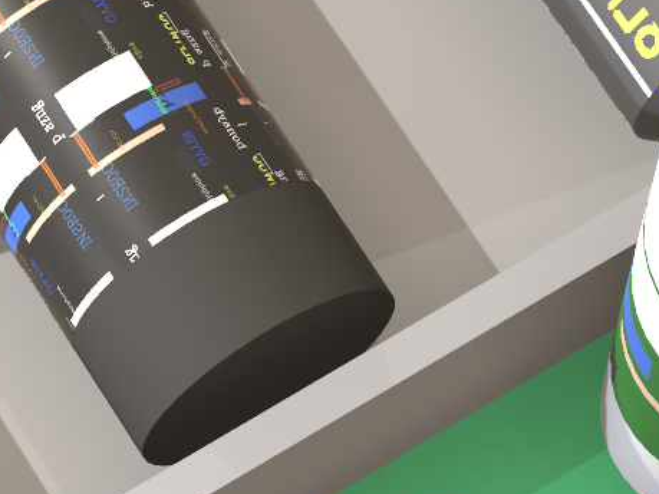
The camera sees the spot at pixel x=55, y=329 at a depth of 126 centimeters.
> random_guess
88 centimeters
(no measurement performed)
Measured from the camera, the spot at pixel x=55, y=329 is 126 centimeters away.
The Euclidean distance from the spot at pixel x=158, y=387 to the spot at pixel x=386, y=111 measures 15 centimeters.
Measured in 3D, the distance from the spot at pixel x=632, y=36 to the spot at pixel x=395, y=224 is 10 centimeters.
